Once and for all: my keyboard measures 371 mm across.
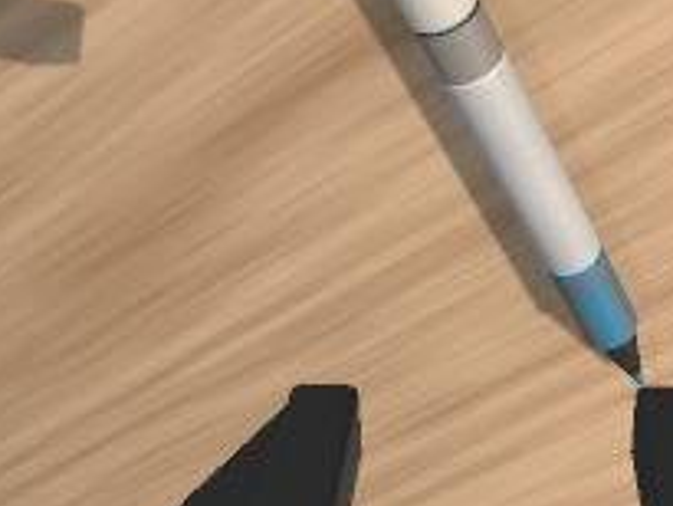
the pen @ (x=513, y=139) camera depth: 143 mm.
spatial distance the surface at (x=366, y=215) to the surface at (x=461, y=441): 69 mm.
